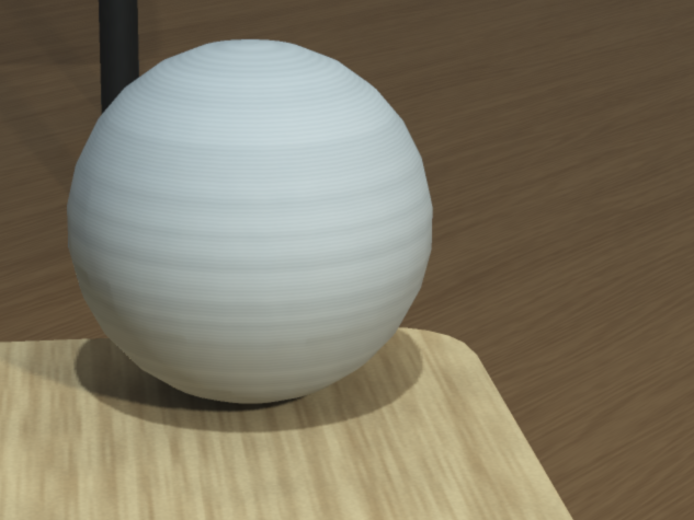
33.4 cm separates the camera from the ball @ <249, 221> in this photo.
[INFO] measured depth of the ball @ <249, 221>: 33.4 cm
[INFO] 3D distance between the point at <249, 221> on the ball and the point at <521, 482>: 6.4 cm
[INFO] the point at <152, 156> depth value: 33.9 cm
